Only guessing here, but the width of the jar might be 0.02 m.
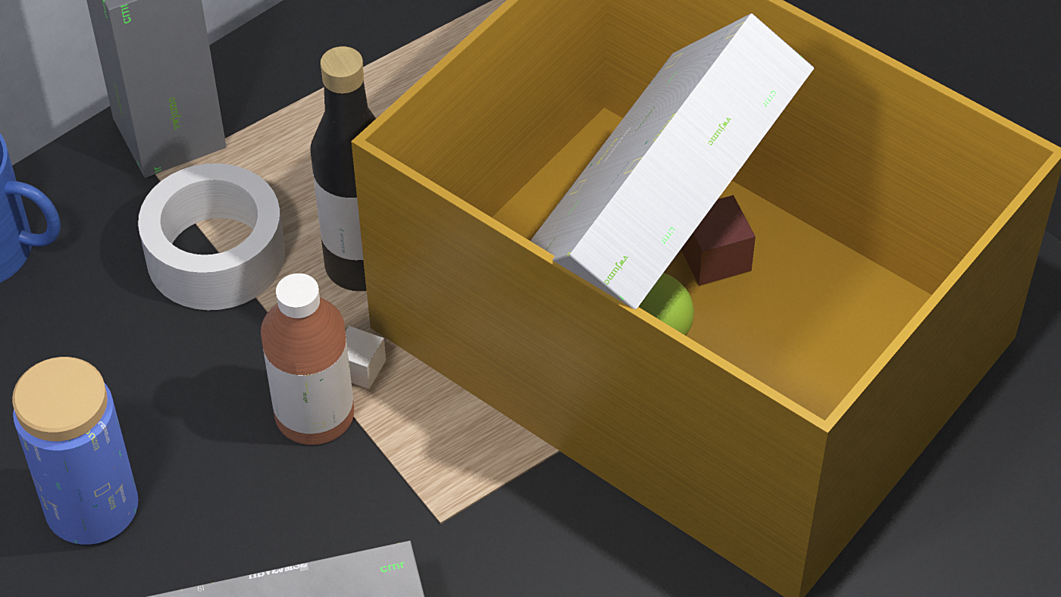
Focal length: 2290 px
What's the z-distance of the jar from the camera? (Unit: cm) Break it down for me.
Real size ≈ 6.7 cm
Opposite edges: (28, 465), (121, 436)
Size in pixels = sqrt((121 - 28)^2 + (465 - 436)^2) = 97 px
Depth = focal length * real size / size in pixels = 2290 * 6.7 / 97 = 158.2 cm
